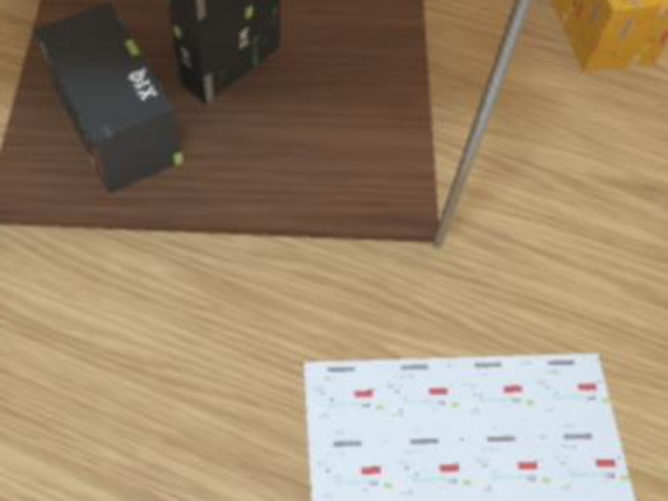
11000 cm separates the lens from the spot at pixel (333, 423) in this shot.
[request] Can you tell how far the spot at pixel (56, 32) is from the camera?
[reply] ~62.7 cm.
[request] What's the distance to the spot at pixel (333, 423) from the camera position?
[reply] 11000 cm can't be right. It looks like about 58.4 cm.
